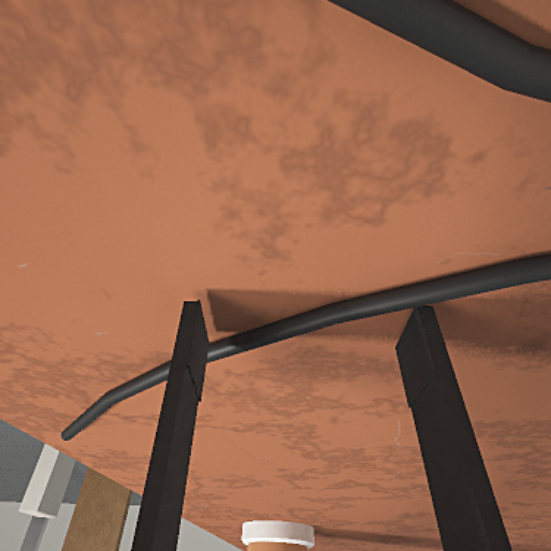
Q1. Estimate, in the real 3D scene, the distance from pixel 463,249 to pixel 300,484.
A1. 26.2 cm

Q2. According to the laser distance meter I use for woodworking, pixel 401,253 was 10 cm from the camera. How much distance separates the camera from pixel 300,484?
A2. 29 cm

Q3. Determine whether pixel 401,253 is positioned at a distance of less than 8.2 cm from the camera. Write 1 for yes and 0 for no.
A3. 0

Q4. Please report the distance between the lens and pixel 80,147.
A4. 7.9 cm

